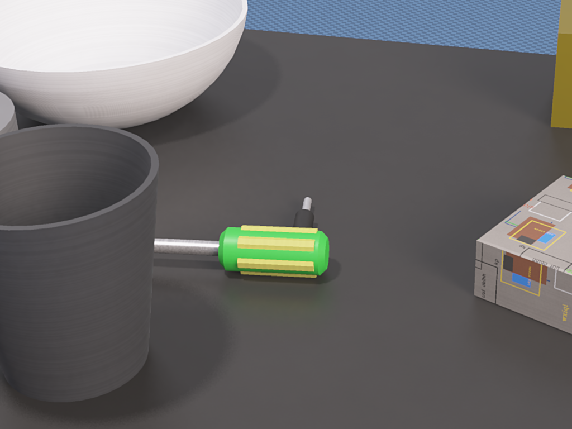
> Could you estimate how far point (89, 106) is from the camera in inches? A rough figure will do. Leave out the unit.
26
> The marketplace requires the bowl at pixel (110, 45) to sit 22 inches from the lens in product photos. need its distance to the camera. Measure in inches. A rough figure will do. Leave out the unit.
31
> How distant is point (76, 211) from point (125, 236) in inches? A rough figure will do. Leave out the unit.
3
